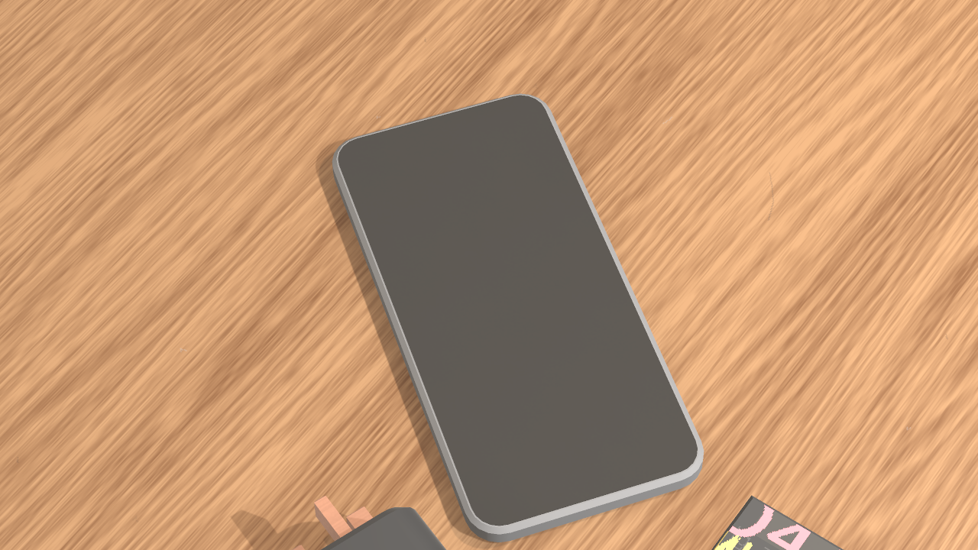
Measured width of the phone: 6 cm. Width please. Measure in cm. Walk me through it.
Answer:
Real size = 6.0 cm (your figure)
No estimate is needed, so the answer is 6.0 cm.
